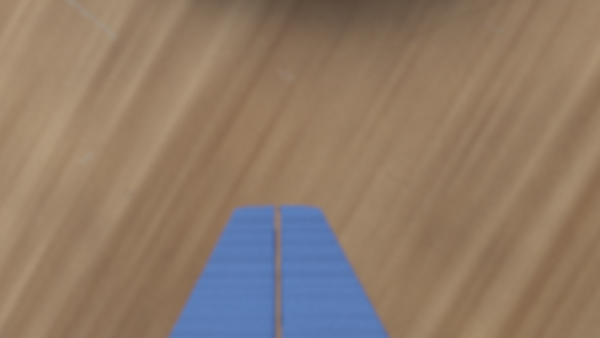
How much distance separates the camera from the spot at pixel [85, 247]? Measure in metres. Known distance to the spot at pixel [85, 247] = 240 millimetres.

You said it's 0.24 m.

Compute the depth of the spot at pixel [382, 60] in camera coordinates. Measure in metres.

That's 0.23 m.

